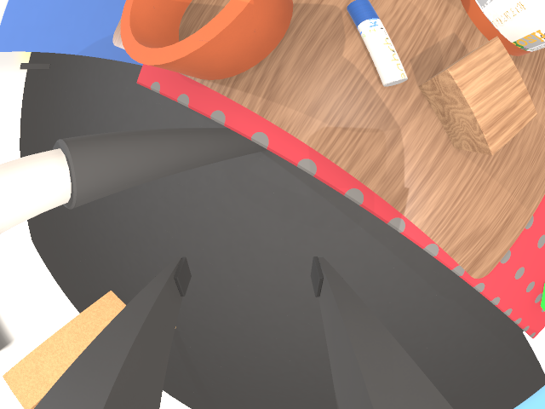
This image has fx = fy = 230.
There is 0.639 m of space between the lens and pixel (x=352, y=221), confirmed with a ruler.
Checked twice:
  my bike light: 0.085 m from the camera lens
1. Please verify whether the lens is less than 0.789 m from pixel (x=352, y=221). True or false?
True.
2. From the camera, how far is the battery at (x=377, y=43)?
Roughly 0.06 m.
